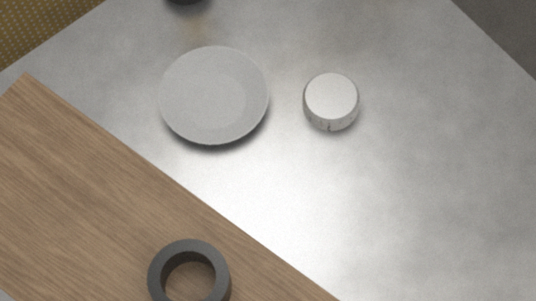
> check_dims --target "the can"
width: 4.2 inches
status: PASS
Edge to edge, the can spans 4.2 inches.
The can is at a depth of 62.8 inches.
